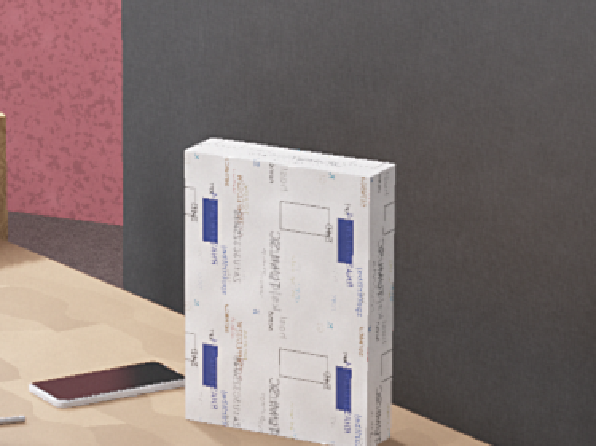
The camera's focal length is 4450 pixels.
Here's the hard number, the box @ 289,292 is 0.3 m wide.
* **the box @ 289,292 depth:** 6.1 m
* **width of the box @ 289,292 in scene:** 0.3 m
